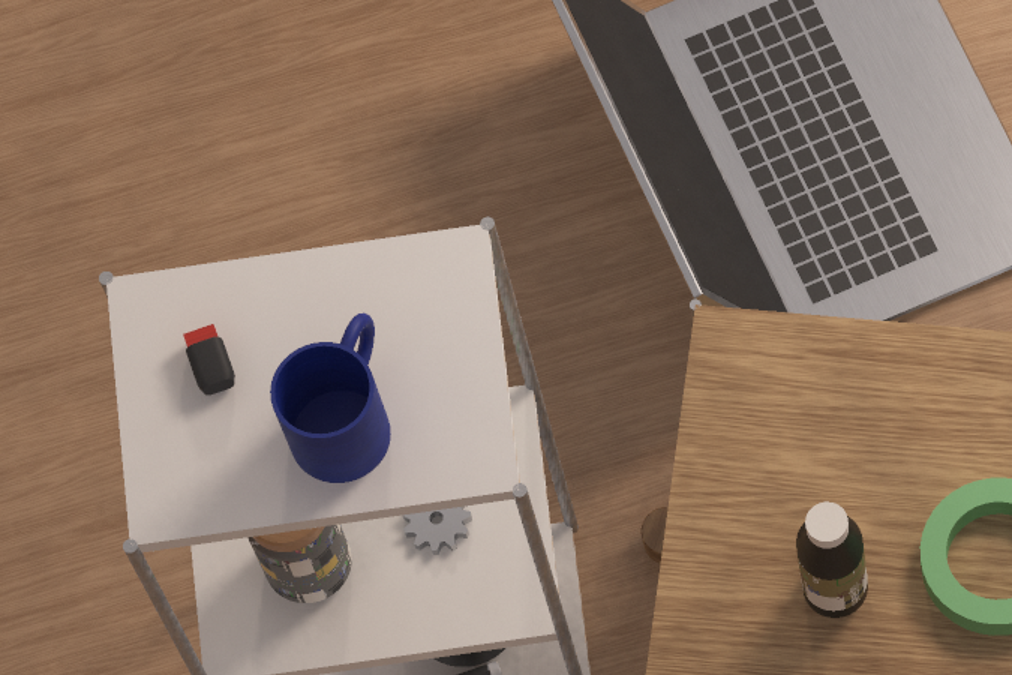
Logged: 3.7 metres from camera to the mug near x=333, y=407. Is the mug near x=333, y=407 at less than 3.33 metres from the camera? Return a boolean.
false

